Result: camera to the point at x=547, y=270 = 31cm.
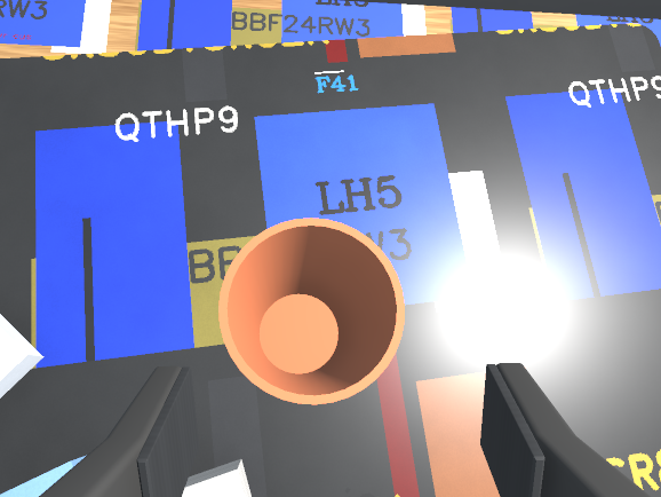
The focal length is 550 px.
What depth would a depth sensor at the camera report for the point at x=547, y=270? 31cm
